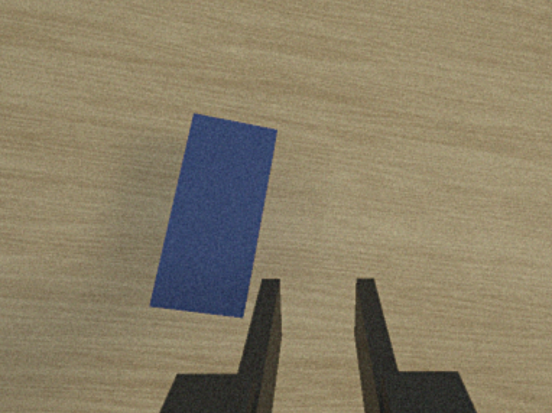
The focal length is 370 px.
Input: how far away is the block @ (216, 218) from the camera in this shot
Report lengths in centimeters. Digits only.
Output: 16
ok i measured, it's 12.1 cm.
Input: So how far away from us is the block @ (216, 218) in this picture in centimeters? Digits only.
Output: 12.1
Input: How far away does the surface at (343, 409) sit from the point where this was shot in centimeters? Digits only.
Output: 15.2
